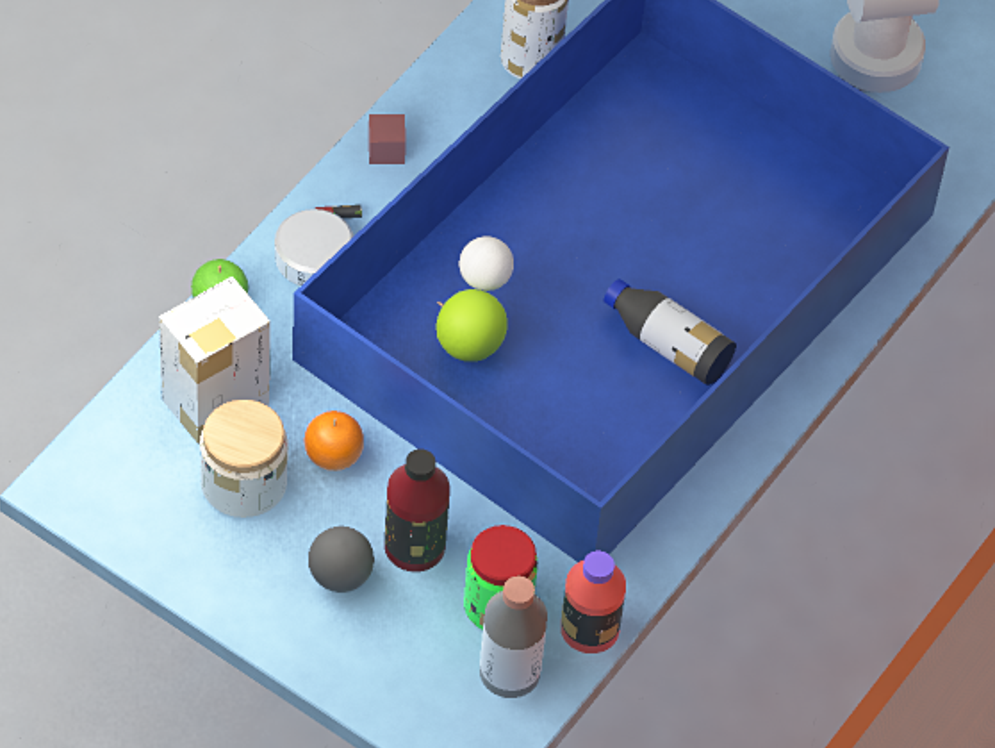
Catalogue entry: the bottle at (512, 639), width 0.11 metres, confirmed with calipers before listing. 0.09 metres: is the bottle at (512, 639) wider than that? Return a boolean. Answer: True
